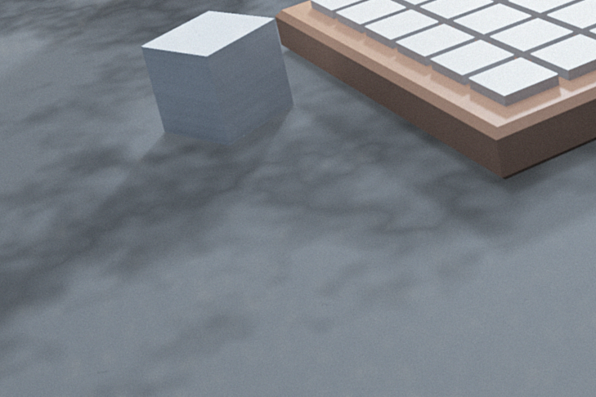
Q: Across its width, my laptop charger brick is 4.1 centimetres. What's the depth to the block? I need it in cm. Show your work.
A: Real span ≈ 3.8 cm
Opposite edges: (154, 96), (283, 60)
Span in pixels = √((283 − 154)² + (96 − 60)²) = 134 px
Focal length ≈ 1170 px
Distance from the camera = focal length × real span / span in pixels = 1170 × 3.8 / 134 = 33.2 cm
